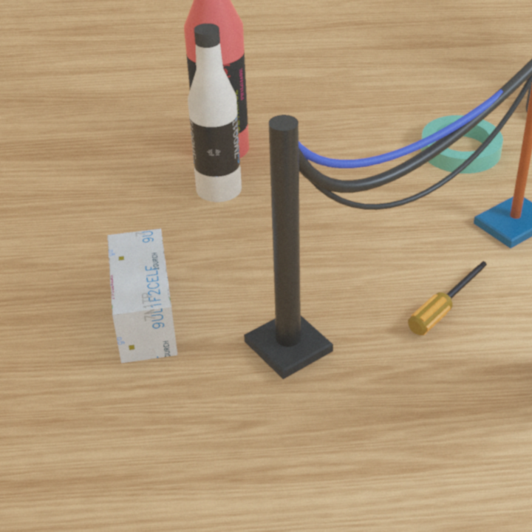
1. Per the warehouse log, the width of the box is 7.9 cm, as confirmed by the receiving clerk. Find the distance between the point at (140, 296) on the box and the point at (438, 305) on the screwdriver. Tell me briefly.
43.8 cm
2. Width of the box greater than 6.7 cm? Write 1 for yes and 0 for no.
1
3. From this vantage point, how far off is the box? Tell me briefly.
135.6 cm.
